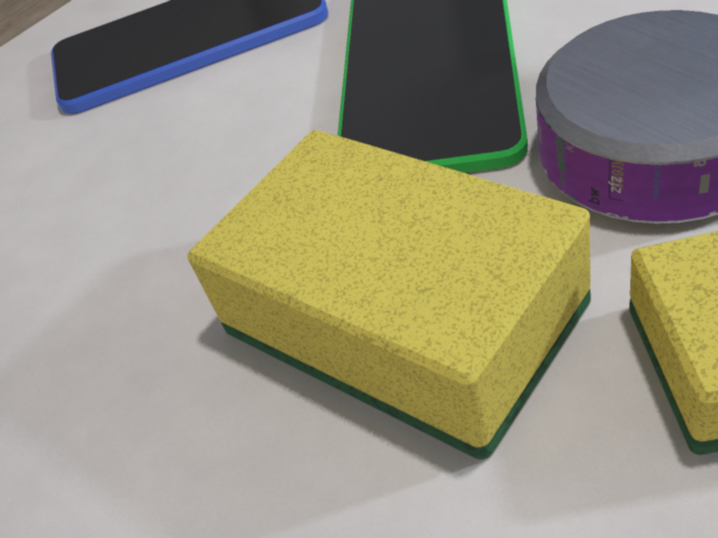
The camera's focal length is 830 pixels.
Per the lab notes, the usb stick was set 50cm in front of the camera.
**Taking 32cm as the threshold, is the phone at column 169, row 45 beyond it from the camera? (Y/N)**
Y.

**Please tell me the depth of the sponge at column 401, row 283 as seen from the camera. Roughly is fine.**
Roughly 23cm.

